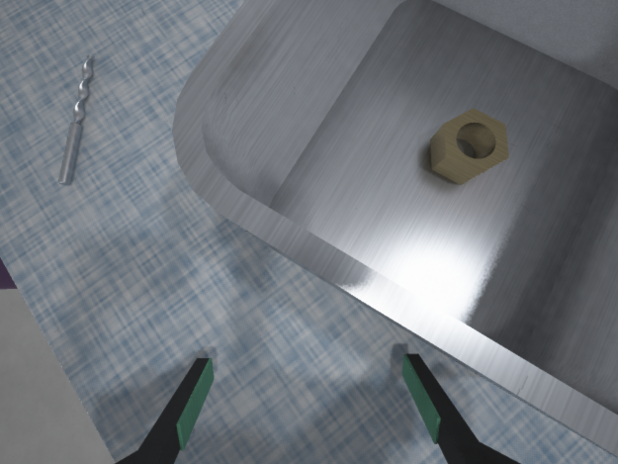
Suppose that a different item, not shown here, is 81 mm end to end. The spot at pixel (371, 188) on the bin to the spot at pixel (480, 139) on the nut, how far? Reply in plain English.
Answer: Roughly 52 mm in a straight line.
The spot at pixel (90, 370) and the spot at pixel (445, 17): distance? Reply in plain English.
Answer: About 235 mm.
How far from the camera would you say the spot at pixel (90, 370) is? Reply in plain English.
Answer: The camera is 114 mm from the spot at pixel (90, 370).
